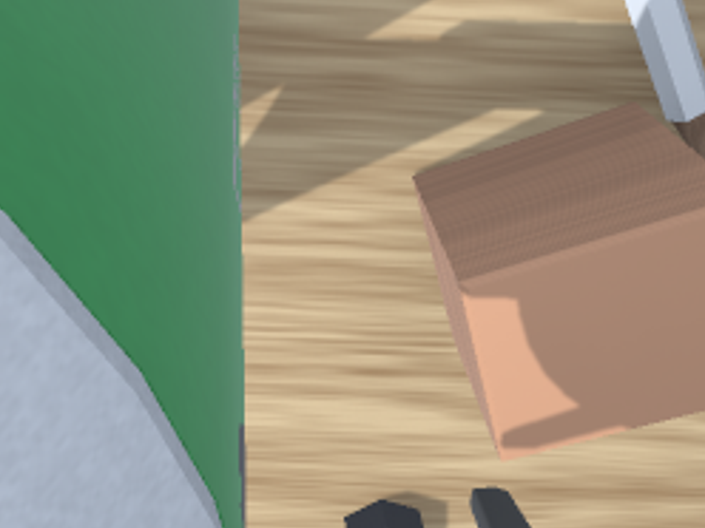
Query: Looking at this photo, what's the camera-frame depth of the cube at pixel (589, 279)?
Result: 11.8 cm
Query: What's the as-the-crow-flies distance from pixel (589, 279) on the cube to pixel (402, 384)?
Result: 6.6 cm
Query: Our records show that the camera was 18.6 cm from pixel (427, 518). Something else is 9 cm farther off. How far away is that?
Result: 27.6 cm
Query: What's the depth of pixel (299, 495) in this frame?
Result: 17.7 cm
